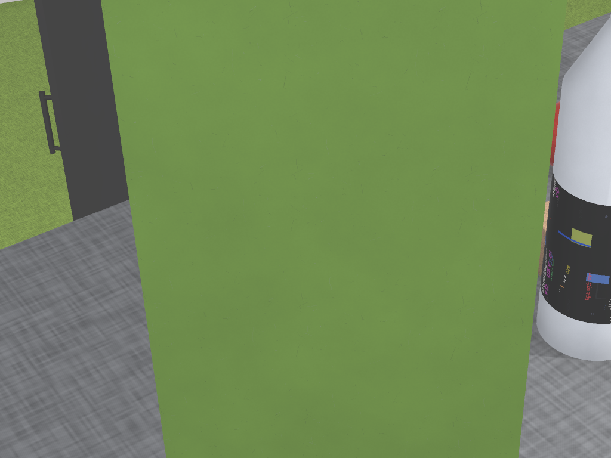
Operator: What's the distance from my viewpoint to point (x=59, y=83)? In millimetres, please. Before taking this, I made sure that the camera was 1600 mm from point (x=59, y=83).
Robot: 1600
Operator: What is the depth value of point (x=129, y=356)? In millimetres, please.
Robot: 776
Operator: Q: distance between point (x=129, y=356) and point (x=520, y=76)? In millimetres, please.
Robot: 415
